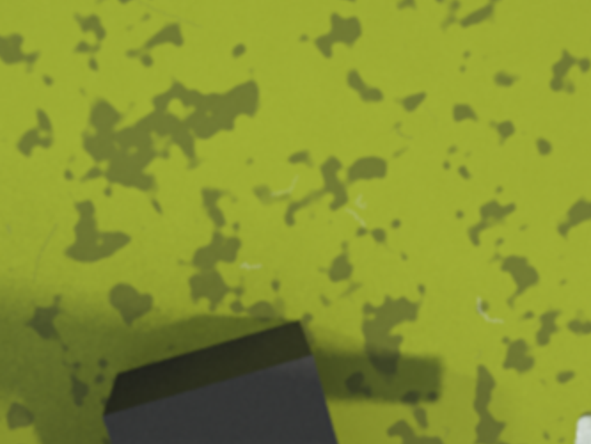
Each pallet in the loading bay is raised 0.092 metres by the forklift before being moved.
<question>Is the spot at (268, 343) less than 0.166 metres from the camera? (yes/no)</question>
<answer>yes</answer>
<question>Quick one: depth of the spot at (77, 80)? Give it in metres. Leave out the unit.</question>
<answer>0.142</answer>
